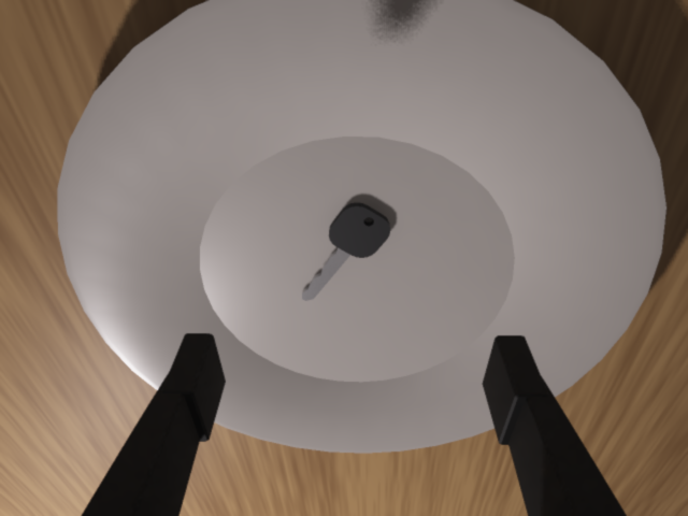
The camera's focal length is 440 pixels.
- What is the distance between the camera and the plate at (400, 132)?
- Roughly 152 millimetres
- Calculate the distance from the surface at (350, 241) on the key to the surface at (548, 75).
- Roughly 88 millimetres
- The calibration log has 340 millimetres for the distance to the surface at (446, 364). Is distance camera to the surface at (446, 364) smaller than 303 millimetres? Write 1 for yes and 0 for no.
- 0
